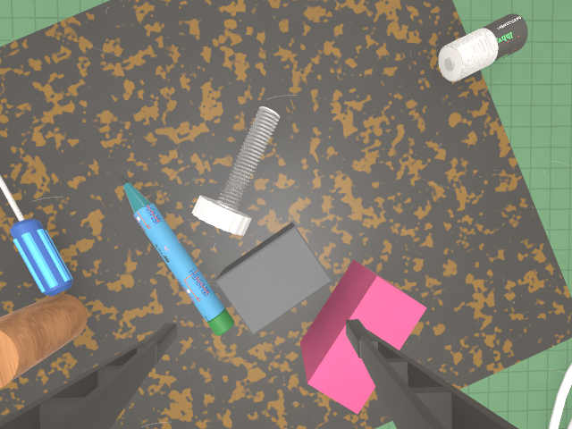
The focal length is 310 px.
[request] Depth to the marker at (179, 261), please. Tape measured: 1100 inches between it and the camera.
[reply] Roughly 8.5 inches. The 1100 inches figure must have the wrong number or unit.
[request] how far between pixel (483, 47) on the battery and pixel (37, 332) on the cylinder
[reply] 13.2 inches.
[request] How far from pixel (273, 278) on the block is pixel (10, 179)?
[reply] 8.1 inches.
